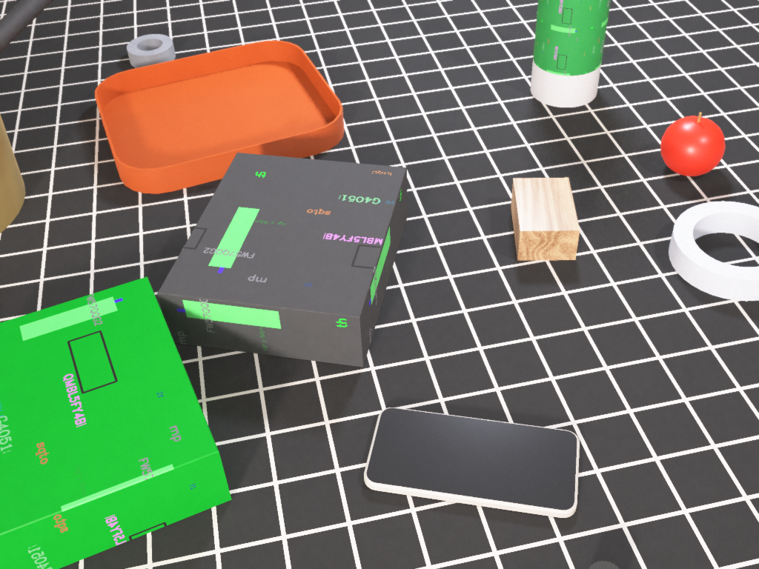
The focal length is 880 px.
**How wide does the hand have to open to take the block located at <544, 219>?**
57 millimeters.

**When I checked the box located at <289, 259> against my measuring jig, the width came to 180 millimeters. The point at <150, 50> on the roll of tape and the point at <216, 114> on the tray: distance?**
163 millimeters.

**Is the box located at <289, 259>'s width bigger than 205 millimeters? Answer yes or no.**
No.

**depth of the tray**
1018 millimeters.

